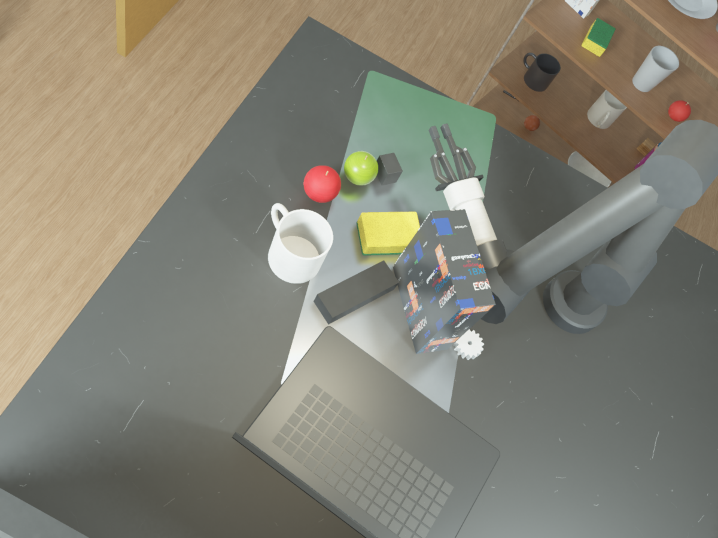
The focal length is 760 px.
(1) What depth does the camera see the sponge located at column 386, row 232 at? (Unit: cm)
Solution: 129.4 centimeters
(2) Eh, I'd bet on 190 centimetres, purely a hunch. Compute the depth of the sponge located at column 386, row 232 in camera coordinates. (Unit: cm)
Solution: 129.4 centimeters
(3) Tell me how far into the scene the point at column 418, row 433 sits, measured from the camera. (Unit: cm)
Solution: 117.8 centimeters
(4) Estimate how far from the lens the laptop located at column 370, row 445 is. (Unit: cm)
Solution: 114.8 centimeters
